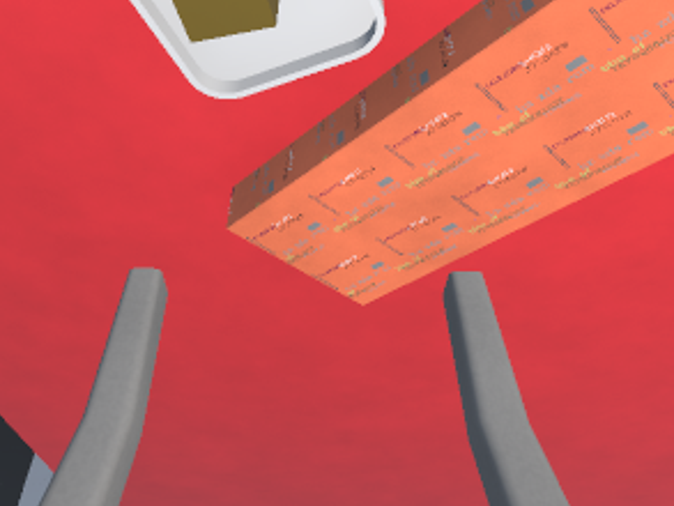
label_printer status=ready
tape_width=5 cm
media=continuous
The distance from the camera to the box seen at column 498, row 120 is 28.3 cm.
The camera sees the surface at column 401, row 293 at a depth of 46.6 cm.
